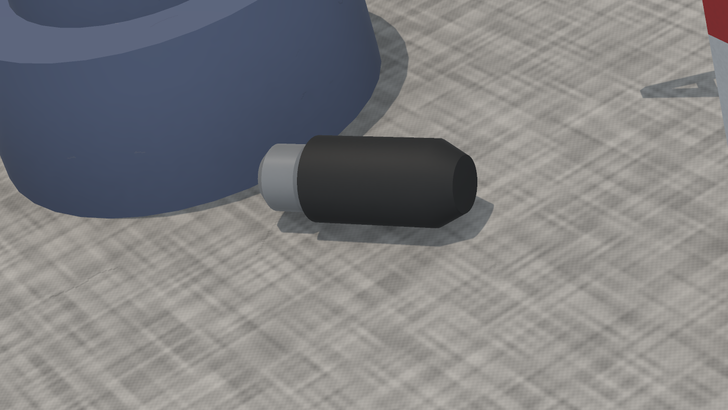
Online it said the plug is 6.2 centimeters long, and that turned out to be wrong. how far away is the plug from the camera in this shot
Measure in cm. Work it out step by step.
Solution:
Physical span ~ 5.5 cm
Edge pixels: (258, 178), (476, 184)
Span in pixels = sqrt((476 - 258)**2 + (184 - 178)**2) = 218 px
Focal length ~ 1970 px
Distance = focal length * physical span / span in pixels = 1970 * 5.5 / 218 = 49.7 cm
